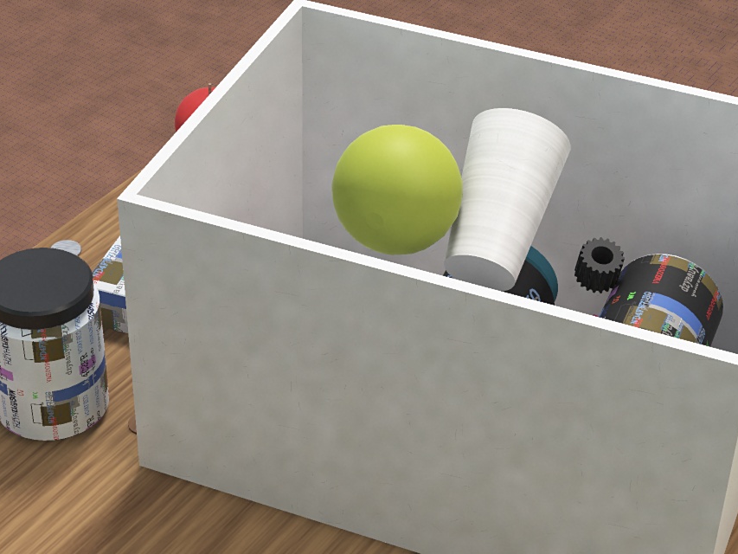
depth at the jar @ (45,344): 113.9 cm.
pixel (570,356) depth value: 97.9 cm.
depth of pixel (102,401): 120.4 cm.
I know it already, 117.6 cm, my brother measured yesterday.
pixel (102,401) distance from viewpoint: 117.6 cm.
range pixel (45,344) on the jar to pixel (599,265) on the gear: 35.4 cm.
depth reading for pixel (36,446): 116.7 cm.
